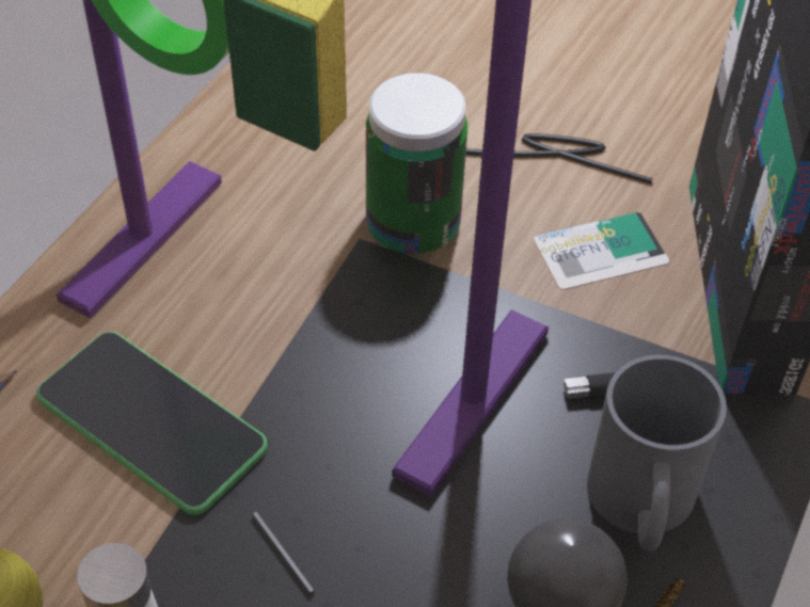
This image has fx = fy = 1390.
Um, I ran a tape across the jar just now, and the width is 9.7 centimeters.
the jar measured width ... 9.7 centimeters
